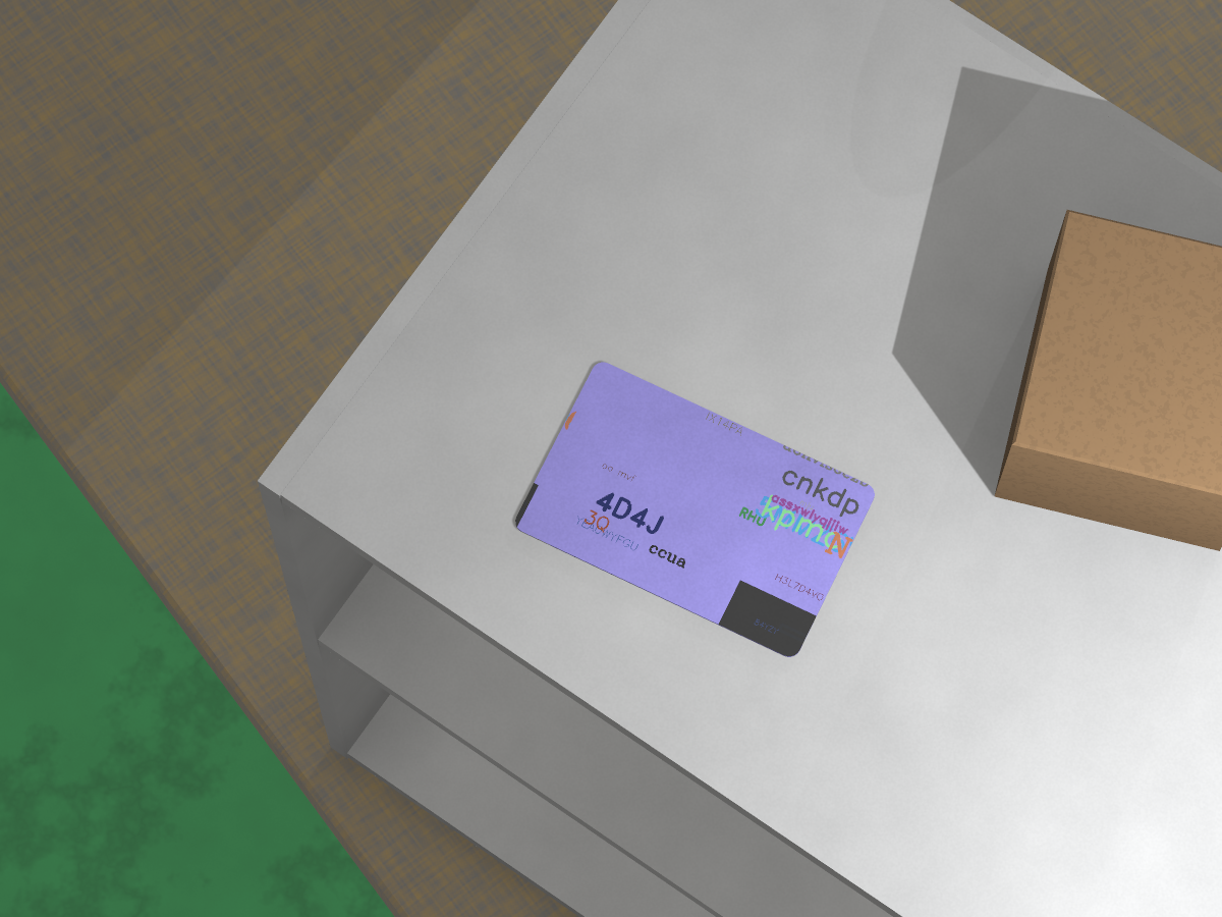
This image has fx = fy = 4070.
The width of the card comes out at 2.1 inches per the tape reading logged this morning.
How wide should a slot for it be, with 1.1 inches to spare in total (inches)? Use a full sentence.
It works out to 3.2 inches.
